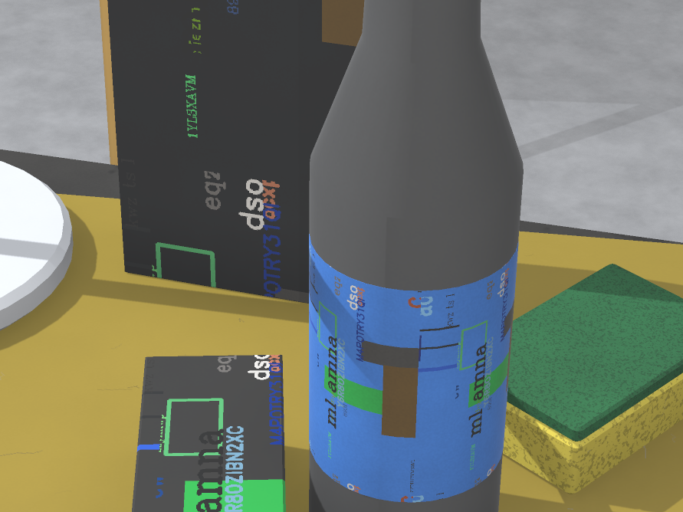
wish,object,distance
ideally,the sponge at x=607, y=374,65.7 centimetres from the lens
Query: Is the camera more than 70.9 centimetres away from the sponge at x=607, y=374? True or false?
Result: false
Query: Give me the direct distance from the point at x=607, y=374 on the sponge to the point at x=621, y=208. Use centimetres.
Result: 164.1 centimetres
